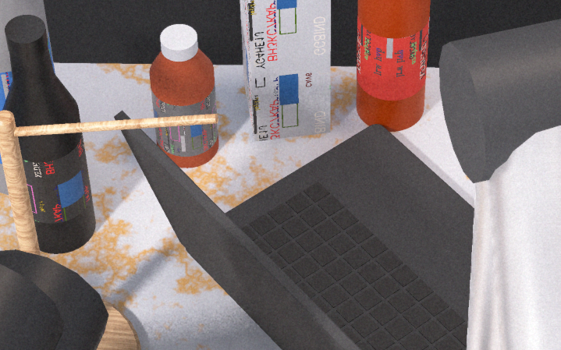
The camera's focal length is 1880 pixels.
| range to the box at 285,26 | 1.54 m. |
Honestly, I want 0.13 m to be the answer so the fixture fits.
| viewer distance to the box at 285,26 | 1.54 m. |
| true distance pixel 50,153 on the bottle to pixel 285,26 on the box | 0.22 m. |
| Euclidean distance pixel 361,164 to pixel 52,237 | 0.27 m. |
